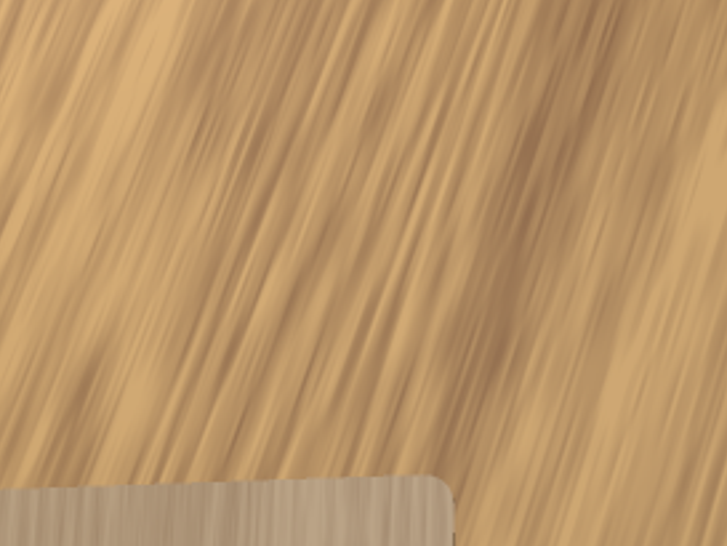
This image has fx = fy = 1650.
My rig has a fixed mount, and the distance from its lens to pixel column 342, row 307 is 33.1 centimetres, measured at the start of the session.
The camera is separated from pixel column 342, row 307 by 33.1 centimetres.
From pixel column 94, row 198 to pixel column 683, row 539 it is 14.1 centimetres.
